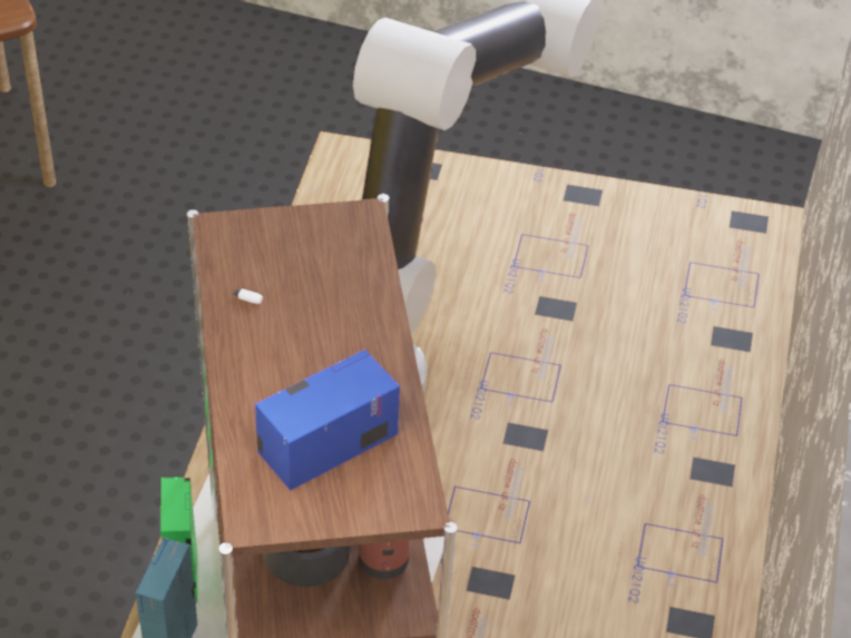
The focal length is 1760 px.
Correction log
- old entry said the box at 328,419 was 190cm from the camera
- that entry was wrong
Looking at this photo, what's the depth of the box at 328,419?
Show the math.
Physical size ≈ 15.1 cm
Opposite edges: (259, 453), (398, 384)
Apparent size = sqrt((398 - 259)^2 + (453 - 384)^2) = 155 px
Depth = focal length * physical size / apparent size = 1760 * 15.1 / 155 = 171.5 cm
